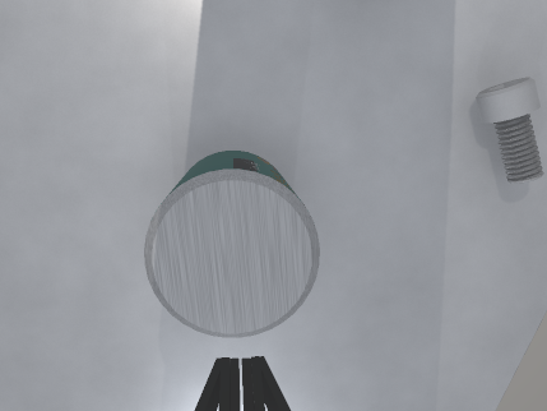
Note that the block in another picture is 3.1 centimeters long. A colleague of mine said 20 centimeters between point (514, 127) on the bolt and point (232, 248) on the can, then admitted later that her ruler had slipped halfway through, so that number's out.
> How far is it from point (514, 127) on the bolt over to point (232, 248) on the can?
19.1 centimeters
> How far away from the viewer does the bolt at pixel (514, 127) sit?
28 centimeters
